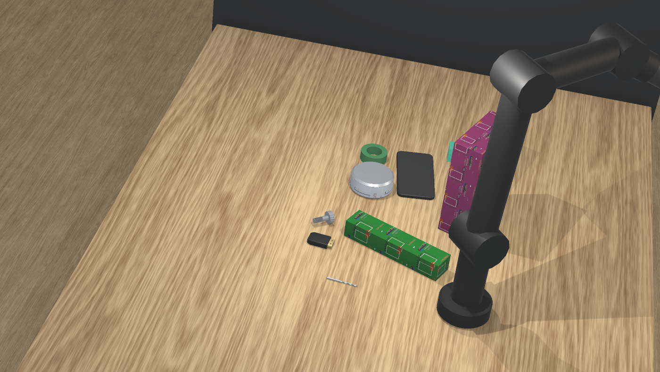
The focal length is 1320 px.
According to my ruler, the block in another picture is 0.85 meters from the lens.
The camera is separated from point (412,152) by 2.7 meters.
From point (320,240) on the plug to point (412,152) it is 0.37 meters.
